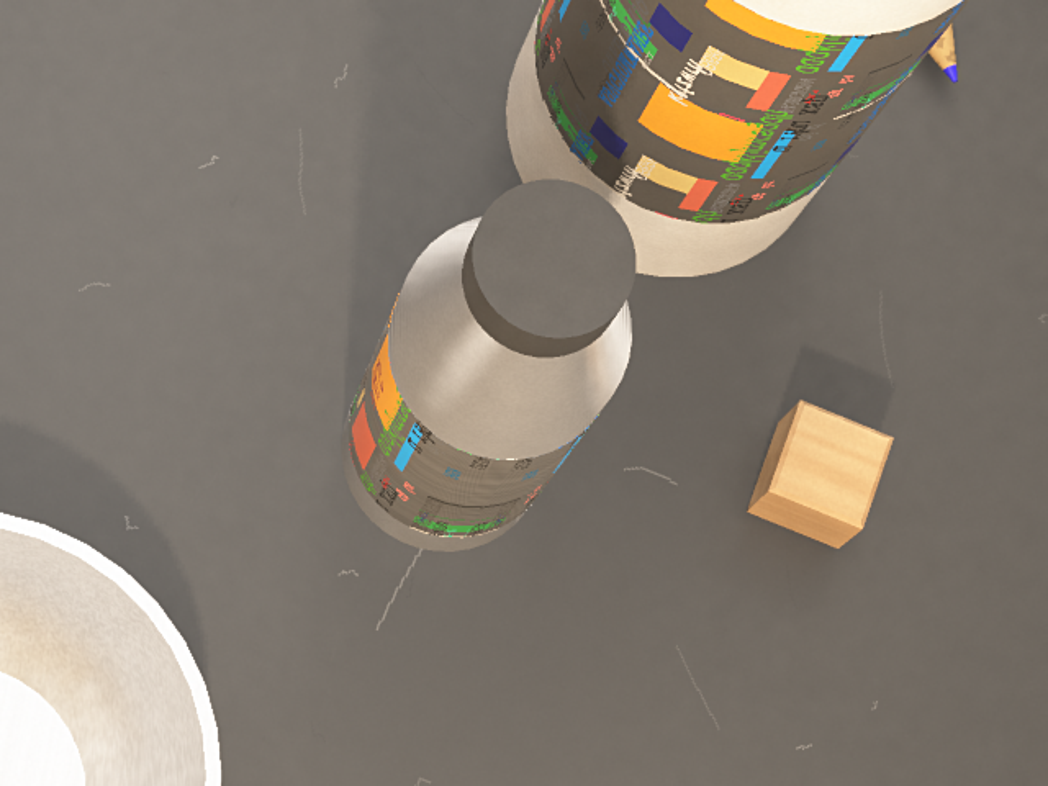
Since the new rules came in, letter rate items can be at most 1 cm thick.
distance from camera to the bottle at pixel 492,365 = 56 cm
